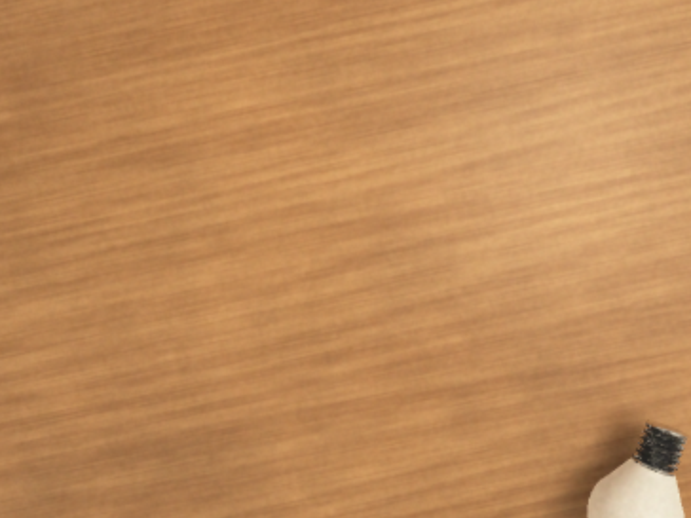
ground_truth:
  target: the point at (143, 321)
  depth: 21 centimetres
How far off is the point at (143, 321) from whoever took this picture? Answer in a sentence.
The range from the camera to the point at (143, 321) is 21 centimetres.
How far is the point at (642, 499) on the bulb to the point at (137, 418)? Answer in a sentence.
The segment joining the point at (642, 499) on the bulb and the point at (137, 418) has a length of 17.9 centimetres.
